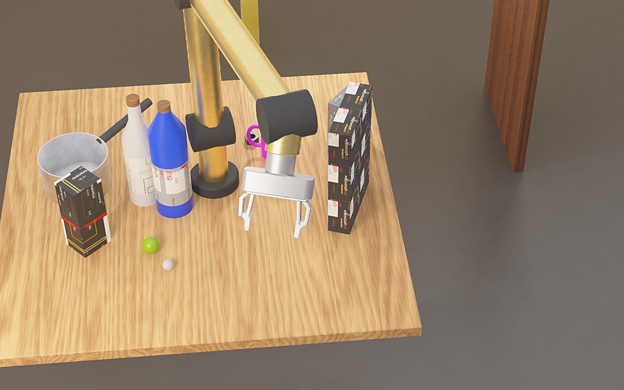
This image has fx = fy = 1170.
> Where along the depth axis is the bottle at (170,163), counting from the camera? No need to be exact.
about 9 feet
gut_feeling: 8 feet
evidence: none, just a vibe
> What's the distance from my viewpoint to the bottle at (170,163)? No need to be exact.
about 9 feet
